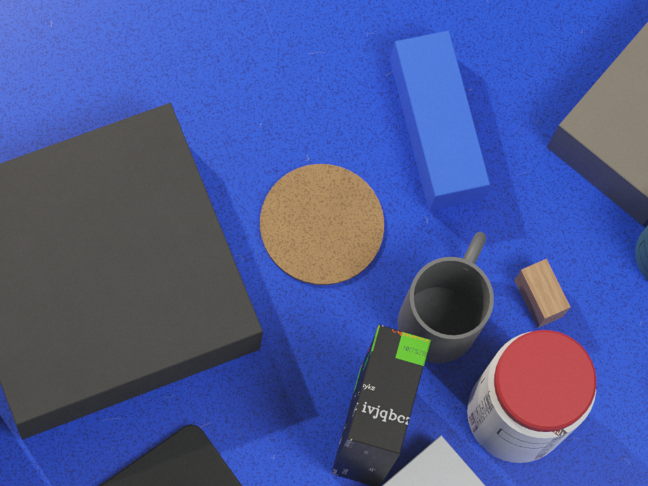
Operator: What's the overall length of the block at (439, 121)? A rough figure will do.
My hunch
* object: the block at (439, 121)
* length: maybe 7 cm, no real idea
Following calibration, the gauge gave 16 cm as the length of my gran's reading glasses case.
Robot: 14 cm
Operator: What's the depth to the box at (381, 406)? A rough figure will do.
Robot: 156 cm
